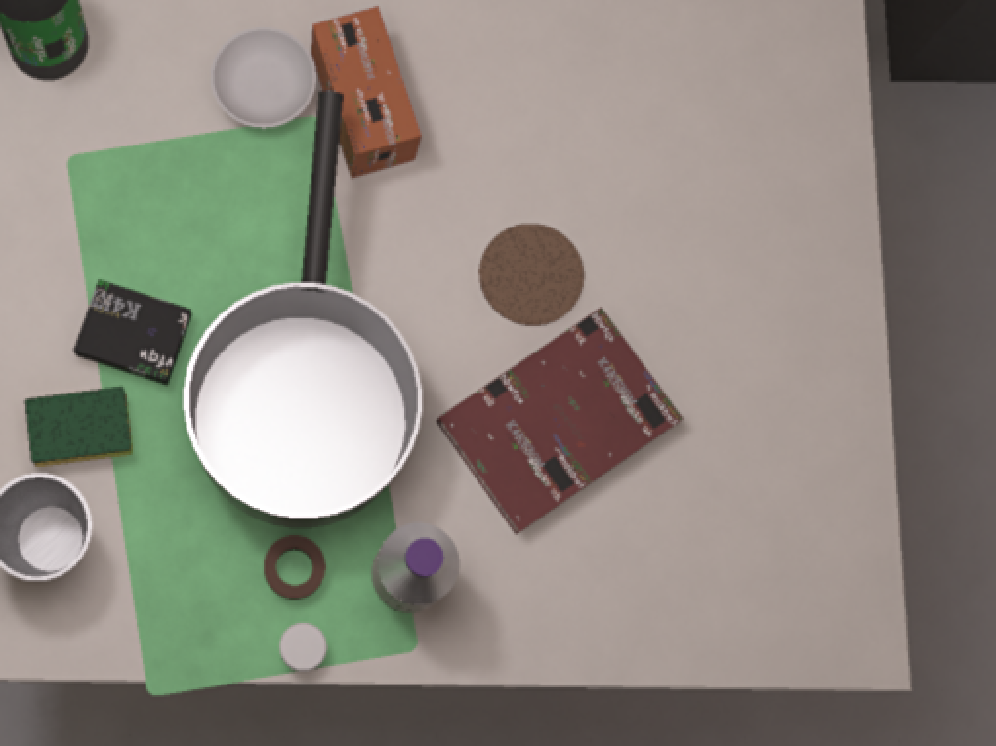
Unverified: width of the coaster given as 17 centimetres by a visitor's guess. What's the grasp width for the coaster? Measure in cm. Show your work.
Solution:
Depth ≈ 174.9 cm
Opposite edges: (479, 274), (582, 274)
Size in pixels = 582 − 479 = 103 px
Focal length ≈ 1910 px
Physical size = depth × size in pixels ÷ focal length = 174.9 × 103 ÷ 1910 = 9.4 cm
